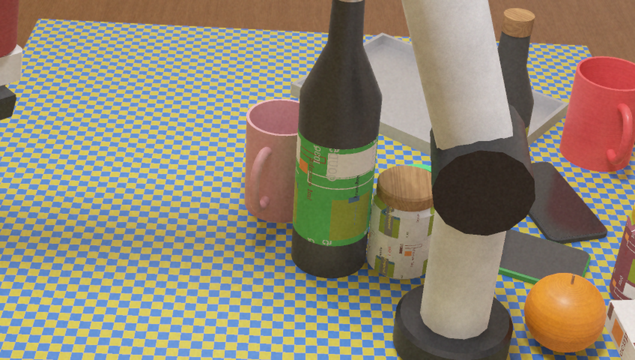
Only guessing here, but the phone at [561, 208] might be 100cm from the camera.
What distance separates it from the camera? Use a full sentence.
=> The range from the camera to the phone at [561, 208] is 115.3cm.
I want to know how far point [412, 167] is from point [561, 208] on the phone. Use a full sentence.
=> The straight-line distance between point [561, 208] on the phone and point [412, 167] is 21.3cm.
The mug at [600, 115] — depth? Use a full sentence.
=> Relative to the camera, the mug at [600, 115] sits at a depth of 119.7cm.
